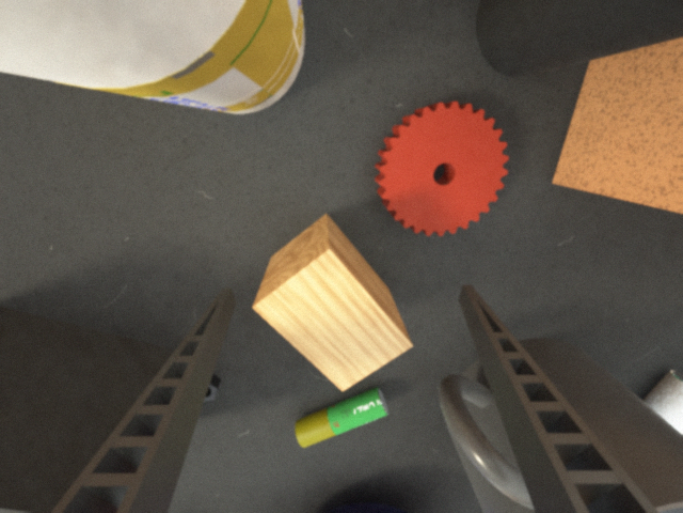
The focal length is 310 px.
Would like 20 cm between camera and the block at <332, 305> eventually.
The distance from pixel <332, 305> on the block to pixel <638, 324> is 18 cm.
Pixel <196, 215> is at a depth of 13 cm.
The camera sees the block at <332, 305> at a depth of 10 cm.
